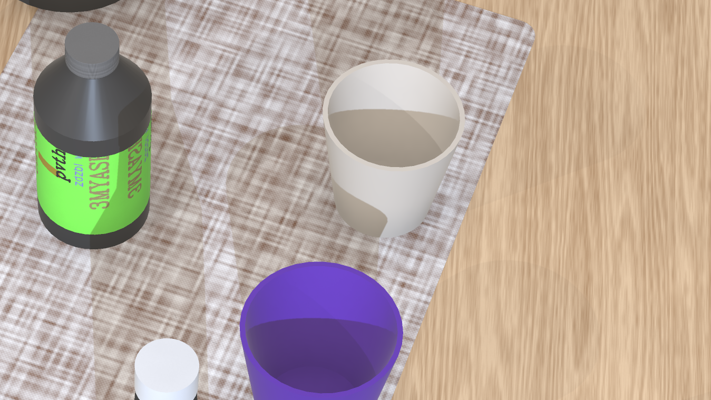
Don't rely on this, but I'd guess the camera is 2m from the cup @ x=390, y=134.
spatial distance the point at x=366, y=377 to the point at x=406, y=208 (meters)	0.1
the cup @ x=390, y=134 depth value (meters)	1.5
